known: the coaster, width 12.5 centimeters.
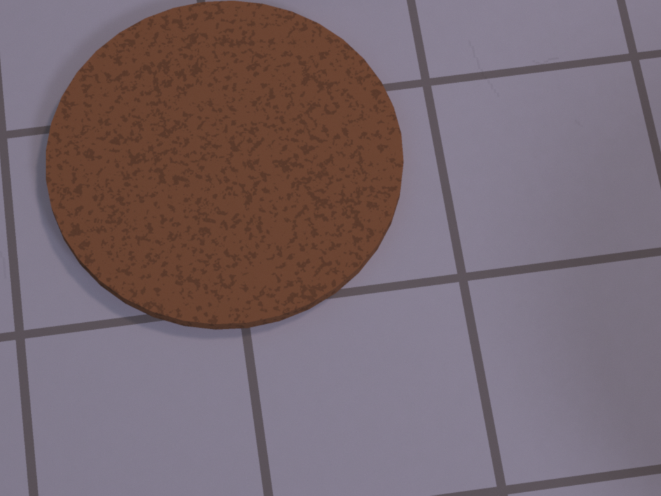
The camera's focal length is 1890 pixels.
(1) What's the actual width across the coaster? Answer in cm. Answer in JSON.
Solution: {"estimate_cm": 12.5}
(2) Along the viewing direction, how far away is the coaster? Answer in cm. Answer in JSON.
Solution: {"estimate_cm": 66.3}
